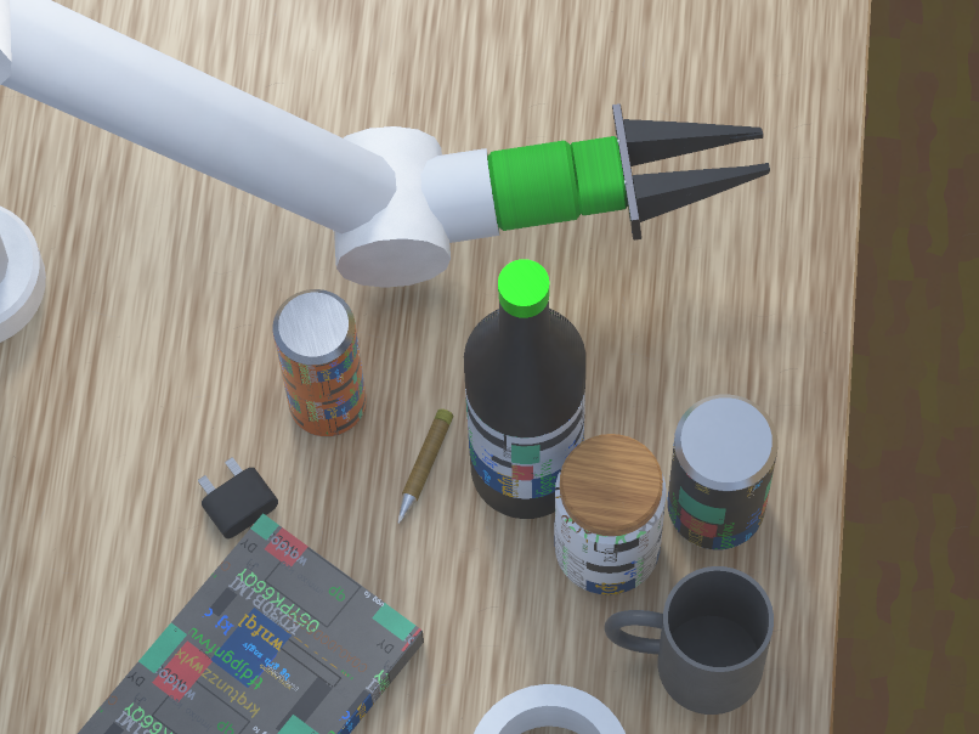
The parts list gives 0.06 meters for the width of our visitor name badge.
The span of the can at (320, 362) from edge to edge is 0.05 meters.
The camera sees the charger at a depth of 1.97 meters.
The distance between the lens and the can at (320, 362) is 1.89 meters.
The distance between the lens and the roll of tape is 1.91 meters.
